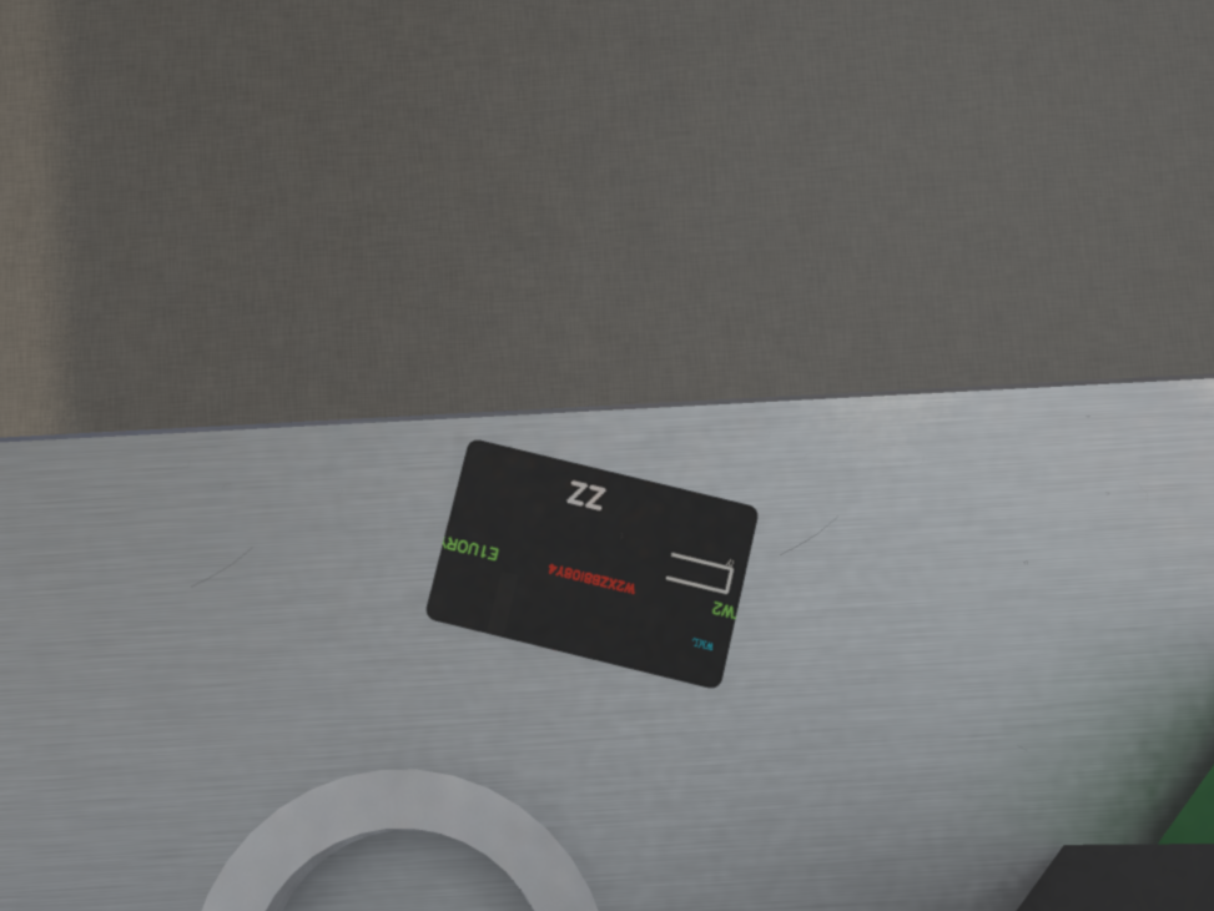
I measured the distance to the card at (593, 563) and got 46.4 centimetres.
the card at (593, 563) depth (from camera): 46.4 centimetres.
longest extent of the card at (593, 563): 7.7 centimetres.
